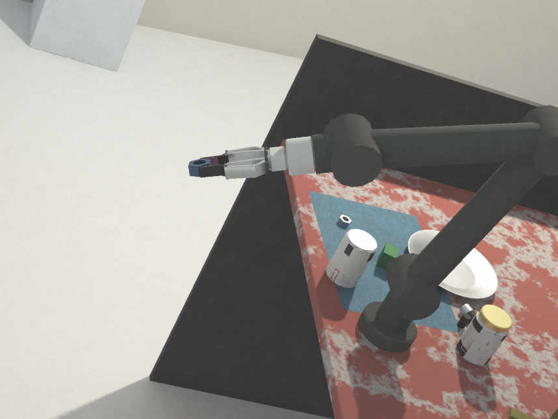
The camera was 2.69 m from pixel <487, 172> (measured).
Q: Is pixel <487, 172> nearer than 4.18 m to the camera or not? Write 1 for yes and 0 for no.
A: 1
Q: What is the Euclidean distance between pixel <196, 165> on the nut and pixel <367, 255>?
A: The 3D distance between pixel <196, 165> on the nut and pixel <367, 255> comes to 0.42 m.
